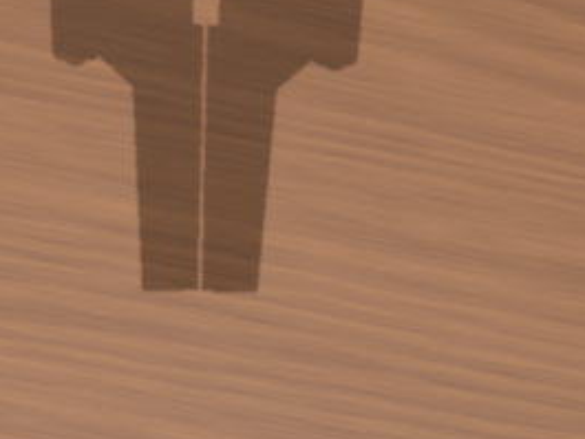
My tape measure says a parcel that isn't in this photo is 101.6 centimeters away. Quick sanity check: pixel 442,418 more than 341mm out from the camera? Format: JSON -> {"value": false}
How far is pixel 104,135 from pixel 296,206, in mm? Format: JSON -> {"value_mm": 38}
